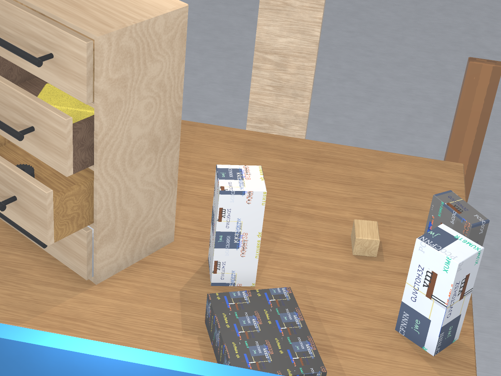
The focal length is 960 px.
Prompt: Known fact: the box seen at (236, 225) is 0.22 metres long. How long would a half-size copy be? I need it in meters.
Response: 0.11

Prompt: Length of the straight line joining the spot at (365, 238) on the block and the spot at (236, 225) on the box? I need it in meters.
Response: 0.29

